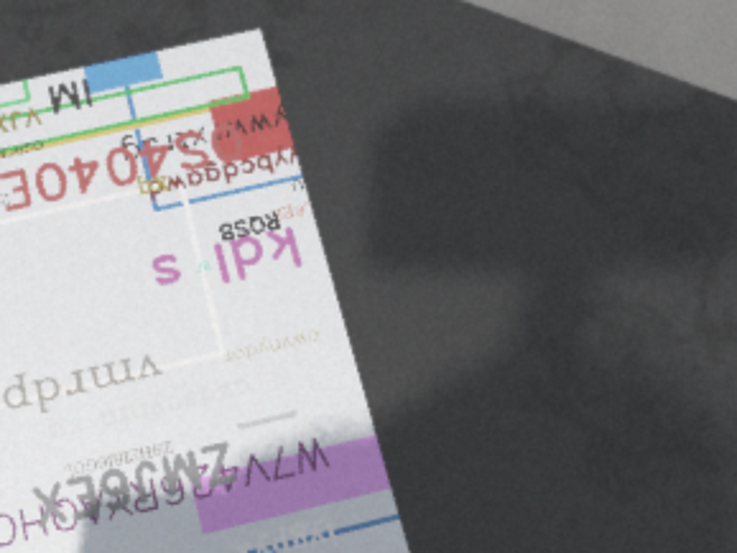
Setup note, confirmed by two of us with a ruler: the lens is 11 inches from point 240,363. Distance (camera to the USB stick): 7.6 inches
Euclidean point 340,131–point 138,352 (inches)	4
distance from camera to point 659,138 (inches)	13
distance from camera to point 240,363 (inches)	11
